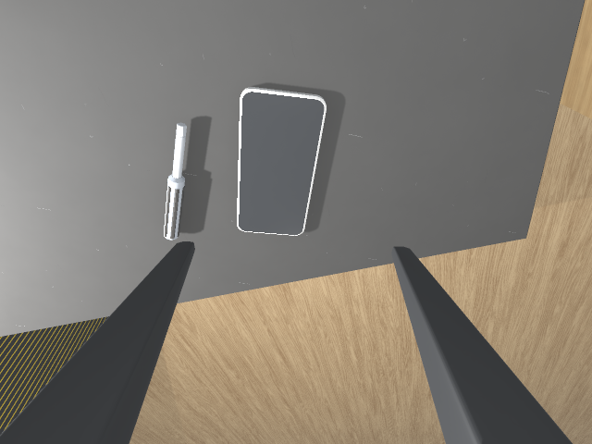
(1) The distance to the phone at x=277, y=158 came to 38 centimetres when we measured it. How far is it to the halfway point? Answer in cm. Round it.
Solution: 19
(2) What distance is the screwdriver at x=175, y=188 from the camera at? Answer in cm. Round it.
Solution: 39
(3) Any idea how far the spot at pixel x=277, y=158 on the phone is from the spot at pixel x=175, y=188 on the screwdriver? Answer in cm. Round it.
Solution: 12
